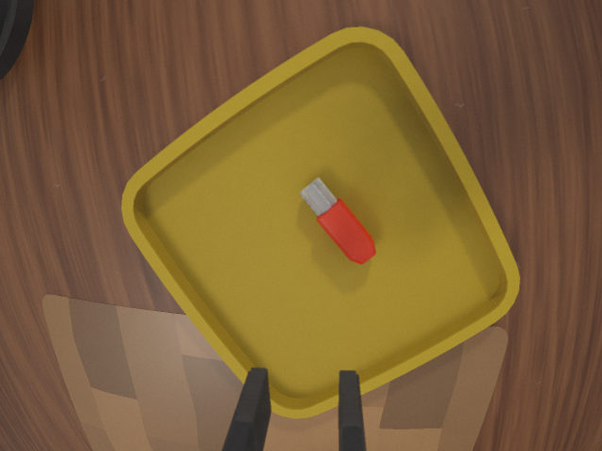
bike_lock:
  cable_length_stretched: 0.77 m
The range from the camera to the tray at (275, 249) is 0.2 m.
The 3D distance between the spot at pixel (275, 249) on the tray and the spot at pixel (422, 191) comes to 0.085 m.
